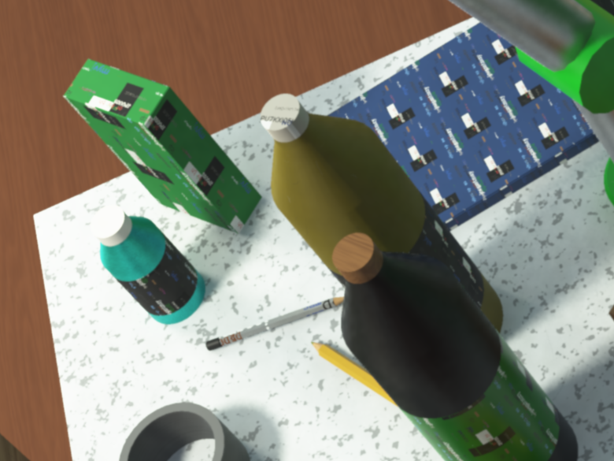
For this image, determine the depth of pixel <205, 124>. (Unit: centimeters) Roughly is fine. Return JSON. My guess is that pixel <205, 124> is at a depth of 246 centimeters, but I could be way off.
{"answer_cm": 363}
